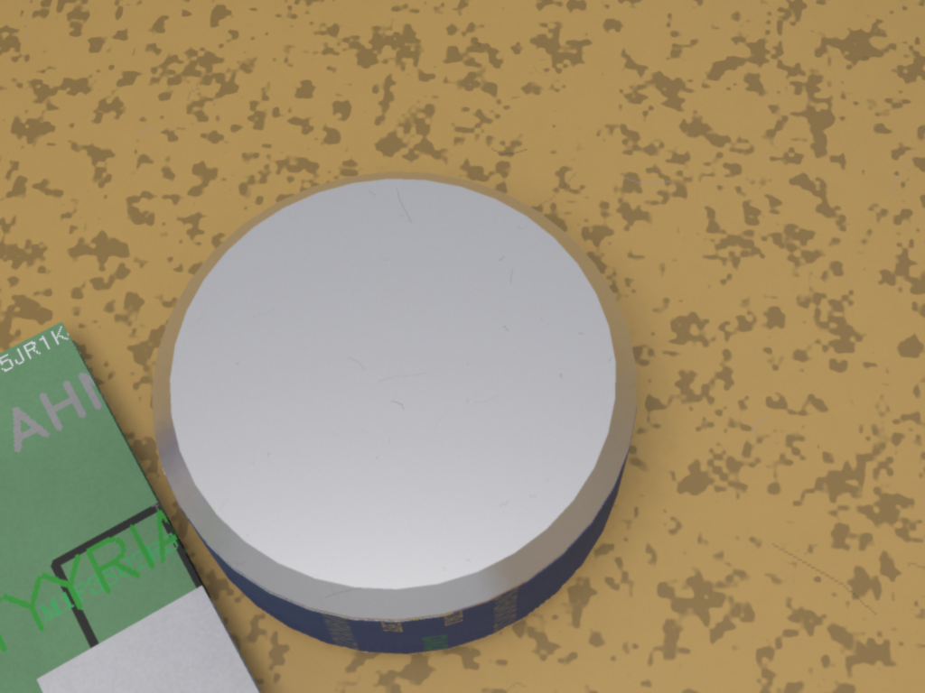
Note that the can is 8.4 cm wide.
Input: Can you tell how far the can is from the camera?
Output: 24 cm.
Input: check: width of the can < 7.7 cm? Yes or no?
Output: No.
